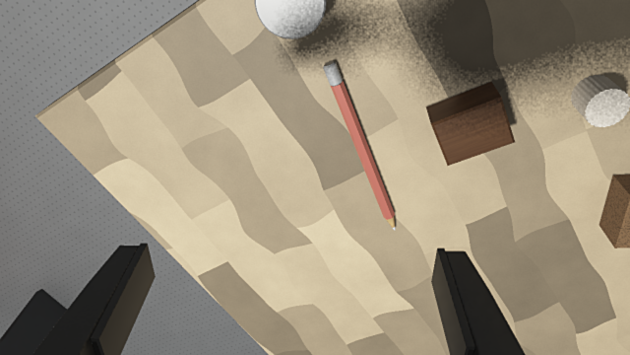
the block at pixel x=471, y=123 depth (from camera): 274 mm.
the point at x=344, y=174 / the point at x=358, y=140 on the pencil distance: 33 mm.
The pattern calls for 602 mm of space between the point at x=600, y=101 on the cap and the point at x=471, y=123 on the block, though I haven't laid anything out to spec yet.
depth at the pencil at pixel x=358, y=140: 306 mm.
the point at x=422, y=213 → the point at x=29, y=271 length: 1704 mm.
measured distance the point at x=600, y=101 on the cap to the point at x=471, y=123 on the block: 71 mm.
